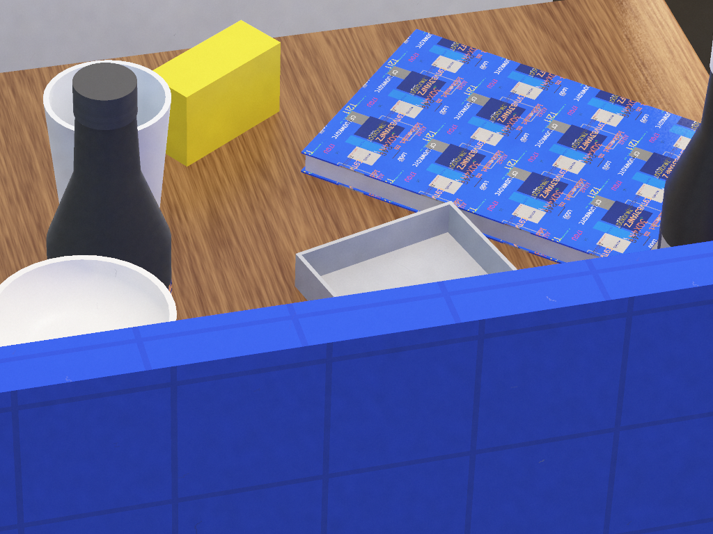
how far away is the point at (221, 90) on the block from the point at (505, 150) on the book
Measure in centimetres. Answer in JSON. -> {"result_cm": 16.4}
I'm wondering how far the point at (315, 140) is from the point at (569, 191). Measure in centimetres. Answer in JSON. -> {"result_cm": 14.8}
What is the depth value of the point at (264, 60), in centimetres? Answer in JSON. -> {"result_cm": 181}
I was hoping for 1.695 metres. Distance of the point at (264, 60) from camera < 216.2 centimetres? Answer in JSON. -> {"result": true}
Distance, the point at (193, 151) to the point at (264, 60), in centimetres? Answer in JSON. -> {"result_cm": 6.7}
